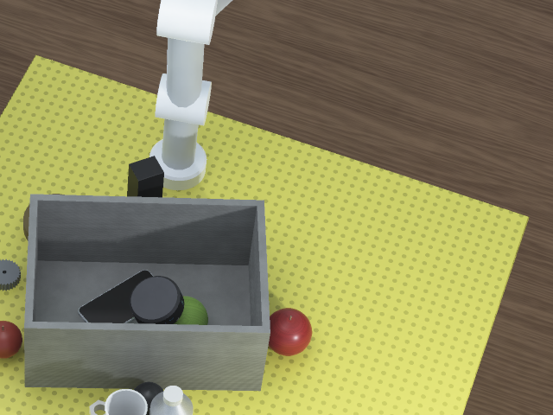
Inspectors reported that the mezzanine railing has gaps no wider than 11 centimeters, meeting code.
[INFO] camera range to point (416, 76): 481 centimeters.
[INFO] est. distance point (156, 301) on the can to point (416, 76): 181 centimeters.
